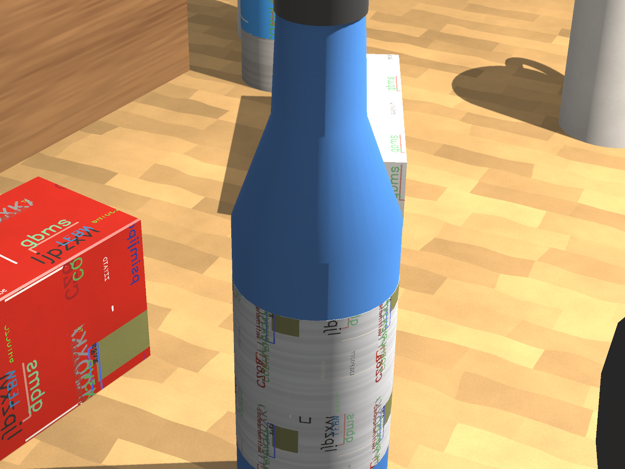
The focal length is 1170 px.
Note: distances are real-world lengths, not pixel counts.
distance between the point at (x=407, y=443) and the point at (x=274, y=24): 380 mm
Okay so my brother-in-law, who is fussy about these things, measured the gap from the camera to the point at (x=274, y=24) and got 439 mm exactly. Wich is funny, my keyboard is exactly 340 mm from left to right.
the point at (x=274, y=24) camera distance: 439 mm
